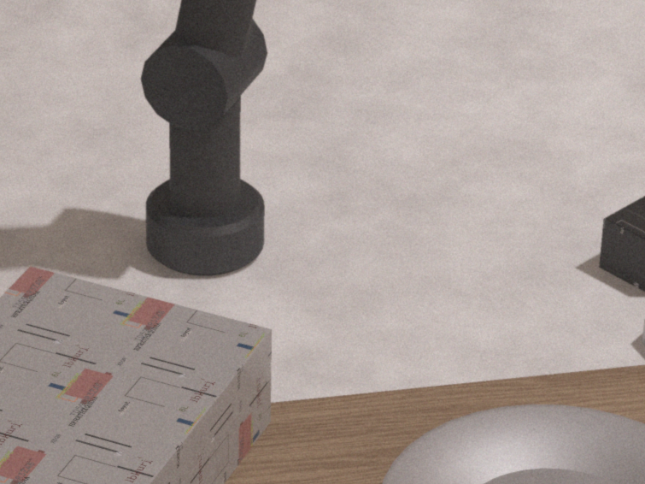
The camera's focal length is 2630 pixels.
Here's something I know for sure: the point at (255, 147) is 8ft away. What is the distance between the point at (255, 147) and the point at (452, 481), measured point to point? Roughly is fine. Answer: It comes to 2ft.
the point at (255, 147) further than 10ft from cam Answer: no
